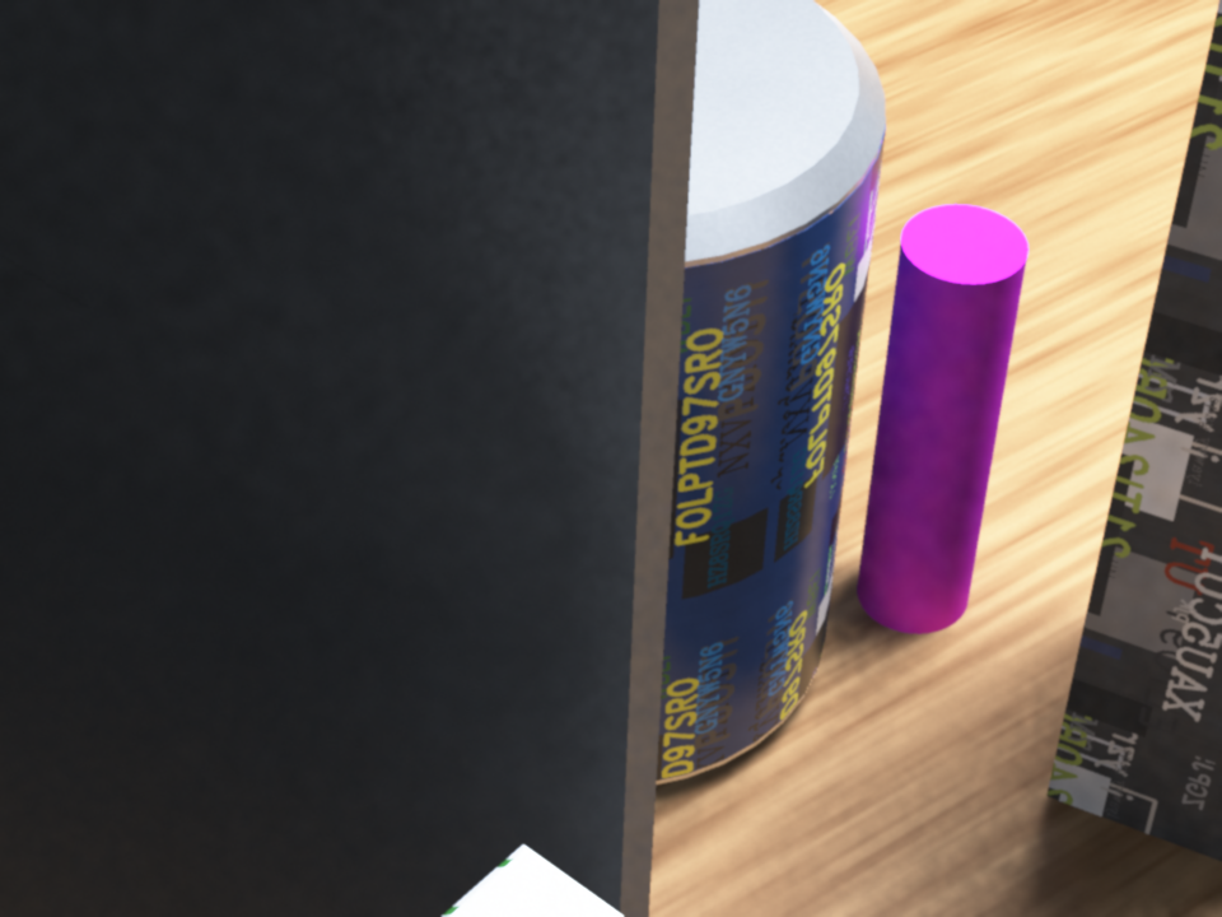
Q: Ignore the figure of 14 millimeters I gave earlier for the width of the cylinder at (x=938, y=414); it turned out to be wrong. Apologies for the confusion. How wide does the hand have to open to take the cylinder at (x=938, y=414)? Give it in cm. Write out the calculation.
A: Depth ≈ 39.7 cm
Edges: (880, 409), (997, 429)
Apparent size = √((997 − 880)² + (429 − 409)²) = 119 px
Focal length ≈ 2580 px
True size = depth × apparent size ÷ focal length = 39.7 × 119 ÷ 2580 = 1.8 cm
